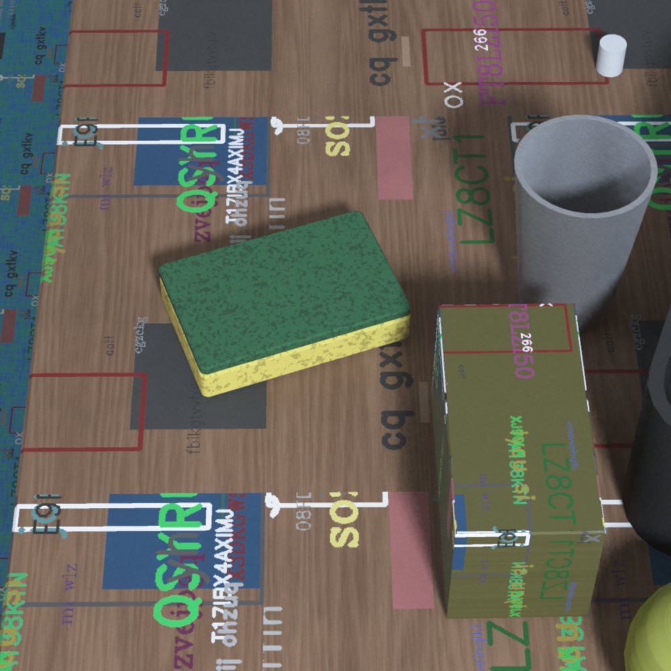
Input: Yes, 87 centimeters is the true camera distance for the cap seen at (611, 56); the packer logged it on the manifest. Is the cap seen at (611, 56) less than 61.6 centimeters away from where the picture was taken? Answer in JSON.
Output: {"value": false}
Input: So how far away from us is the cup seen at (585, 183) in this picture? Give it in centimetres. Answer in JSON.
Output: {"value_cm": 76.9}
